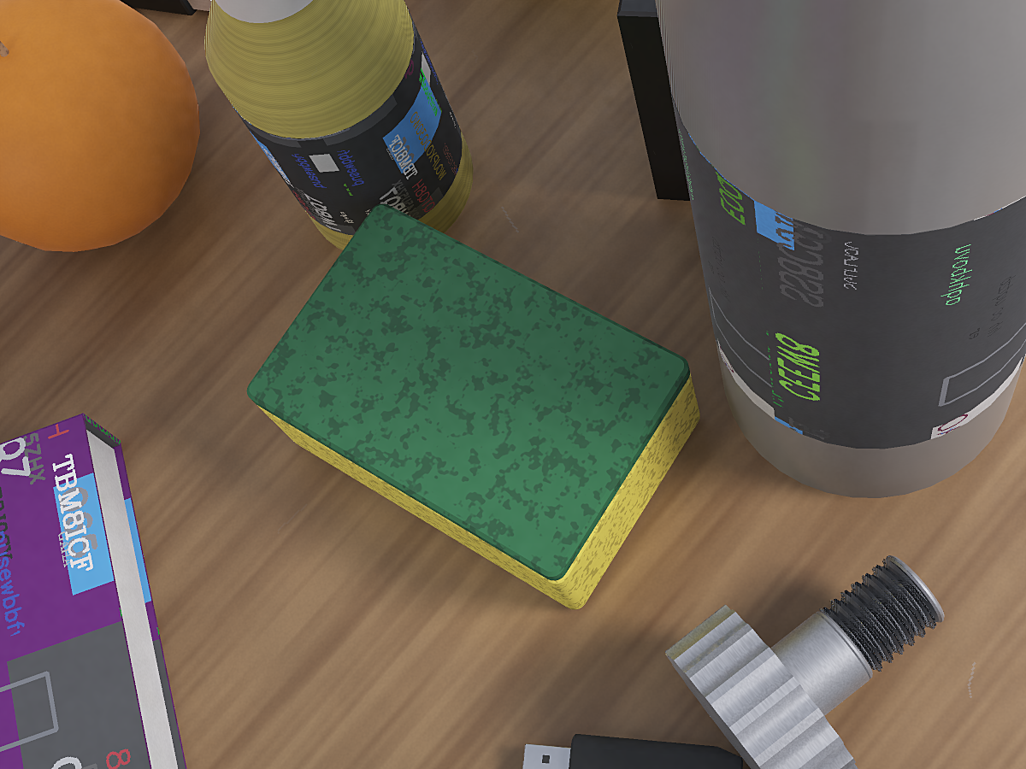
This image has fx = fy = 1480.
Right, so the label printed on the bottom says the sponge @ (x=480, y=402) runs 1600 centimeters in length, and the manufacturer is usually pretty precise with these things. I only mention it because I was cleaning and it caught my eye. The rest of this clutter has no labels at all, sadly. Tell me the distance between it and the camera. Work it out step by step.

1600 centimeters can't be right, so I'll go by the picture.
Physical size ≈ 10.3 cm
Endpoints: (313, 294), (650, 497)
Size in the image = √((650 − 313)² + (497 − 294)²) = 393 px
Depth = focal length × physical size ÷ size in the image = 1480 × 10.3 ÷ 393 = 38.8 cm
